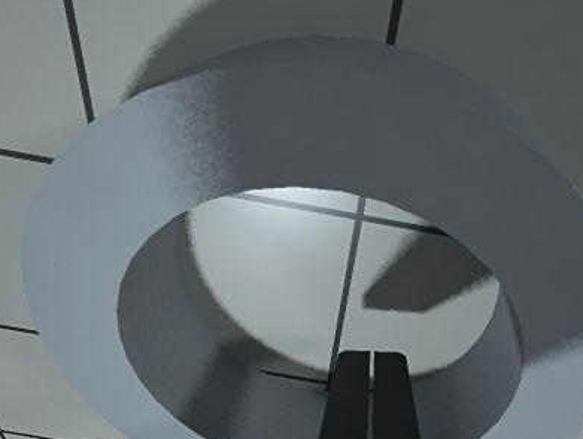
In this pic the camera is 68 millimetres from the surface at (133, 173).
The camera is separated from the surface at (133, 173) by 68 millimetres.
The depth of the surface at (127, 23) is 82 millimetres.
